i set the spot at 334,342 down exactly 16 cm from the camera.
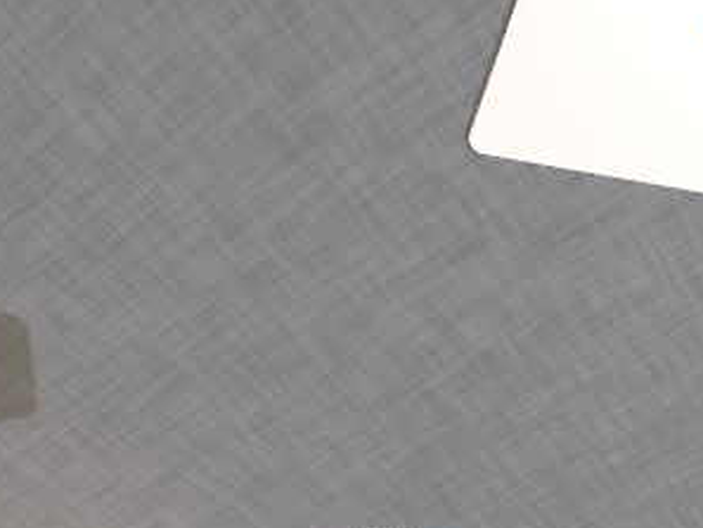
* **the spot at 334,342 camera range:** 16 cm.
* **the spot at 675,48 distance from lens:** 14.5 cm.
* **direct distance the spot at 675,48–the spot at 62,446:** 12.9 cm.
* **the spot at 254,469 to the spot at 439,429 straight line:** 3.9 cm.
